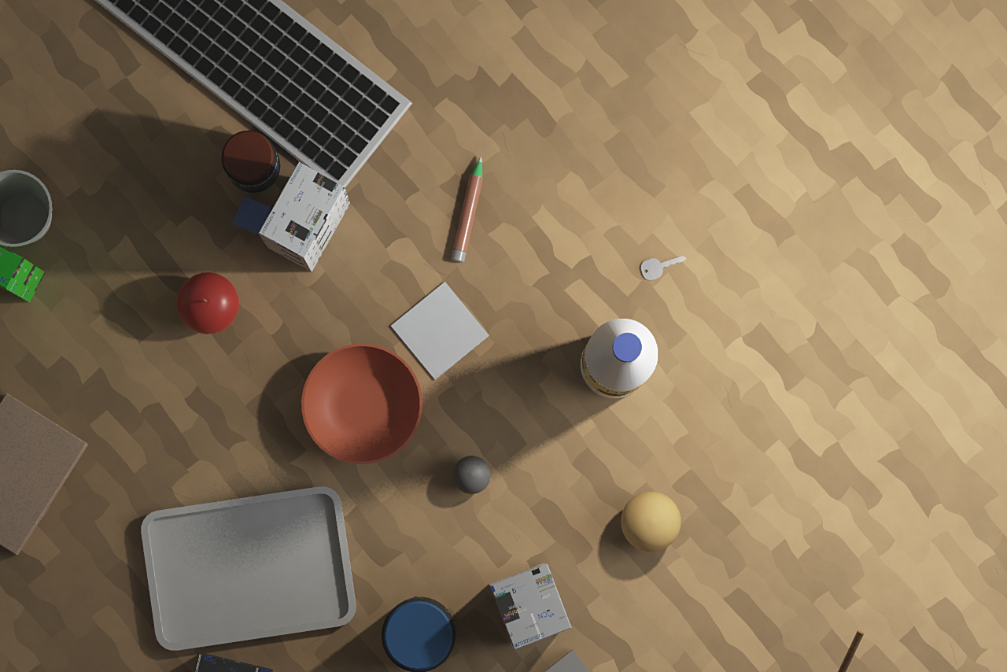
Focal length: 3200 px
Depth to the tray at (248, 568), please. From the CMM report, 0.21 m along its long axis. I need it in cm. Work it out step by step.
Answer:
Actual size = 21.0 cm (from the question)
Edges: (148, 583), (348, 553)
Size in the image = √((348 - 148)² + (583 - 553)²) = 202 px
Distance = focal length · actual size / size in the image = 3200 · 21.0 / 202 = 332.7 cm
